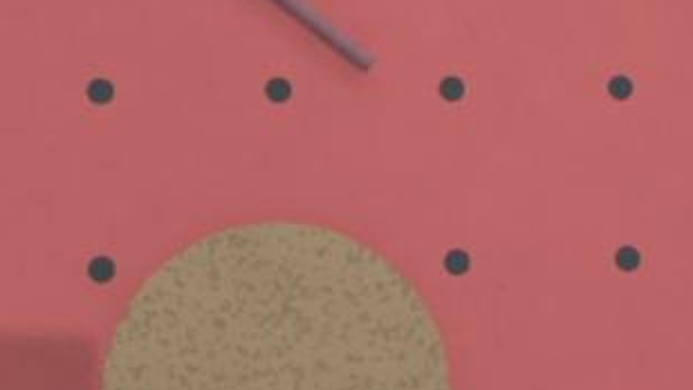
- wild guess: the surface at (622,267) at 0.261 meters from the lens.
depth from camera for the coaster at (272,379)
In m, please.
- 0.194 meters.
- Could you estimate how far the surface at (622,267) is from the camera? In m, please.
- 0.212 meters.
